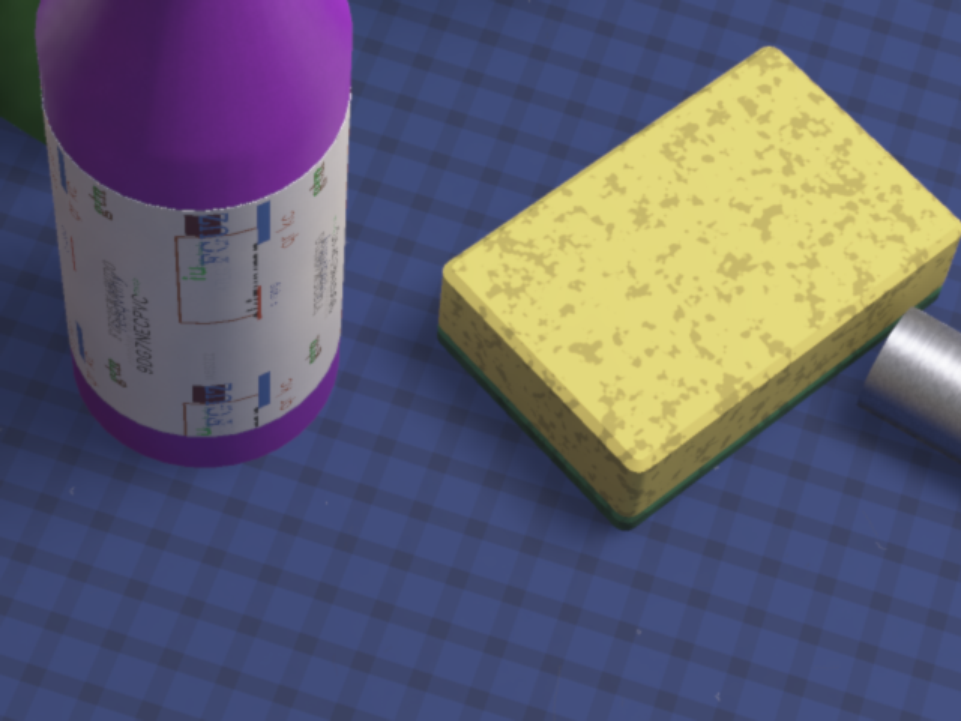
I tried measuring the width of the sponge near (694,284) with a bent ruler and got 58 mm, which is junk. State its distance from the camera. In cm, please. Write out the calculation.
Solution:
True span ≈ 7.3 cm
Edge pixels: (605, 157), (793, 406)
Span in the image = √((793 − 605)² + (406 − 157)²) = 312 px
Focal length ≈ 2940 px
Distance = focal length × true span / span in the image = 2940 × 7.3 / 312 = 68.8 cm
